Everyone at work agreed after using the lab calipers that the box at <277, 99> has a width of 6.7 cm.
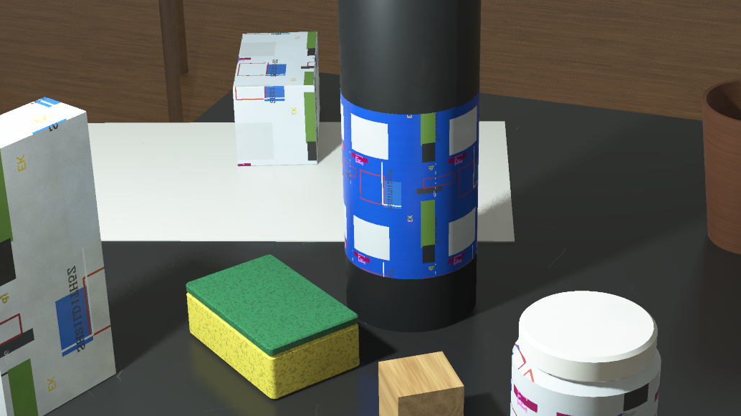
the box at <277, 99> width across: 6.7 cm.
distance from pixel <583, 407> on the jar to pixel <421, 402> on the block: 14 cm.
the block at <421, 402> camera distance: 88.1 cm.
